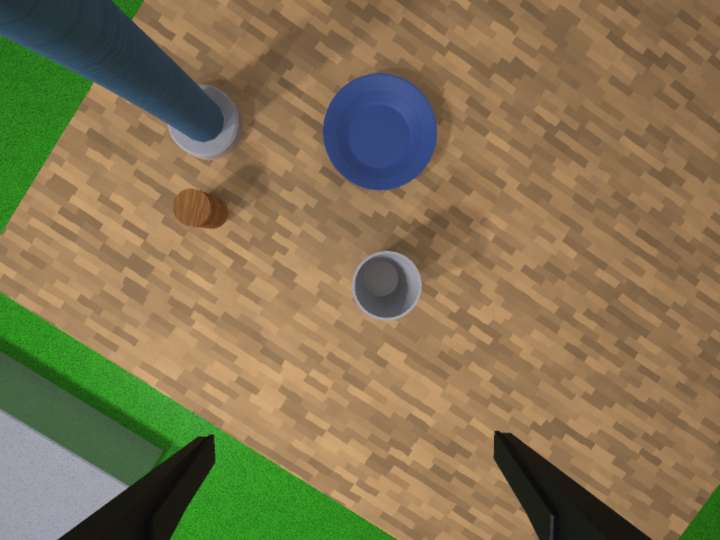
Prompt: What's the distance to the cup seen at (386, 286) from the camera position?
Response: Approximately 47 cm.

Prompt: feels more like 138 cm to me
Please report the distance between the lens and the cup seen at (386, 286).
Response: Approximately 47 cm.

